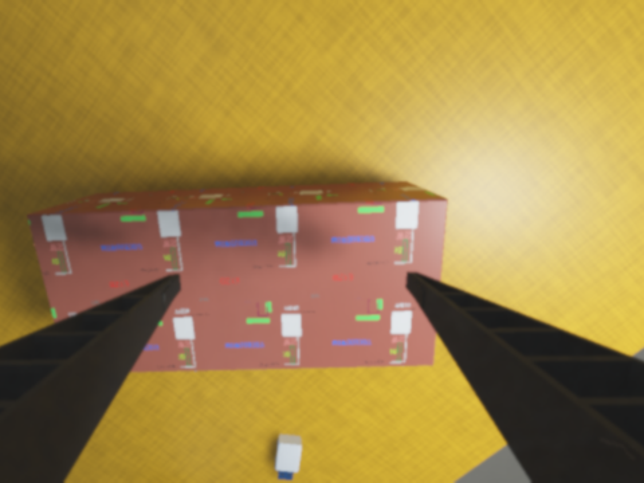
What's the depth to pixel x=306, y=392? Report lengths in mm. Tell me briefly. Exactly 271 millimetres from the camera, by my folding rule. From what you told me, 271 millimetres.
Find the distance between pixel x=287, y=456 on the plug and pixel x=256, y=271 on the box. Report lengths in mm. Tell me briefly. It comes to 185 millimetres.
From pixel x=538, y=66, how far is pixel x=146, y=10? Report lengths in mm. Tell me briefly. I get 223 millimetres.
